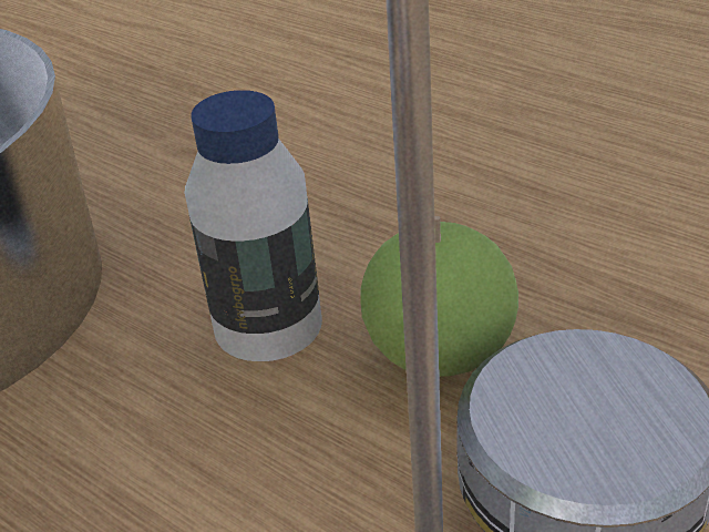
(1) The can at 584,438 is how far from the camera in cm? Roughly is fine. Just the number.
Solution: 31
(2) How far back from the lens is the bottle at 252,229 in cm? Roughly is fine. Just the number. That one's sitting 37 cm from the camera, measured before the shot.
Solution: 37
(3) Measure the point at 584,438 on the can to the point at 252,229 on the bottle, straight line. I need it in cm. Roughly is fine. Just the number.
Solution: 14
